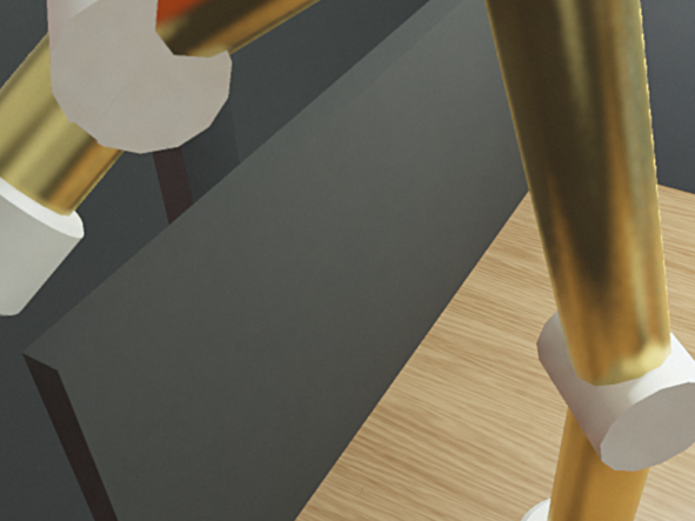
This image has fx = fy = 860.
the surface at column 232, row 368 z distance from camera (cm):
45.6
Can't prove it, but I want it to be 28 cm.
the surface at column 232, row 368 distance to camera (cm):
45.6
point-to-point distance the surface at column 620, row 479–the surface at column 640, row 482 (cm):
1.9
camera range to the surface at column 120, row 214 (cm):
234
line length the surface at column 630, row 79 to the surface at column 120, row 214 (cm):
217.9
